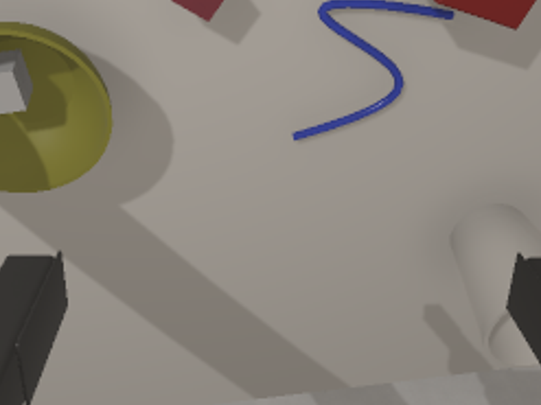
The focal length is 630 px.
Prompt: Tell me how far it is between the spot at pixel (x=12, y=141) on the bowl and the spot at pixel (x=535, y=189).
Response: Roughly 0.38 meters

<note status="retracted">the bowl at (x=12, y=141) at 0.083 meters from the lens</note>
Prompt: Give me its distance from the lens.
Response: Roughly 0.379 meters

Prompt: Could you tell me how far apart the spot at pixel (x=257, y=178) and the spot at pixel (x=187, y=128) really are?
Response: Roughly 0.067 meters

